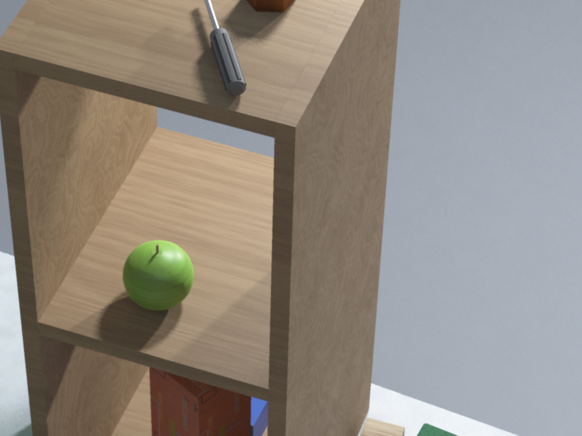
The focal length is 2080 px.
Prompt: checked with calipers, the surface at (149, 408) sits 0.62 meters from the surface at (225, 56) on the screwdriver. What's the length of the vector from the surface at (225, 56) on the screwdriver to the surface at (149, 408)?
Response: 0.62 meters, going by the figure you gave.

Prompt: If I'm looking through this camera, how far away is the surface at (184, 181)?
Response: 1.83 meters from the camera.

